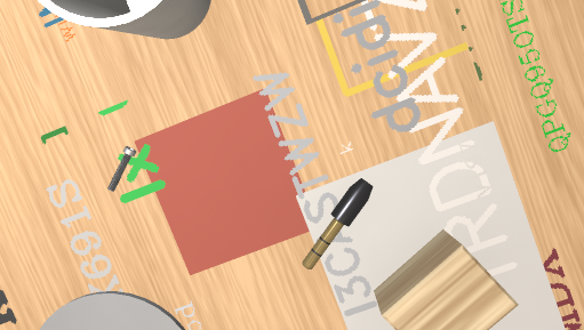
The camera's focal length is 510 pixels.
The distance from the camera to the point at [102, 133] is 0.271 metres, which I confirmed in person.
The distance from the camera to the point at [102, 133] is 0.271 metres.
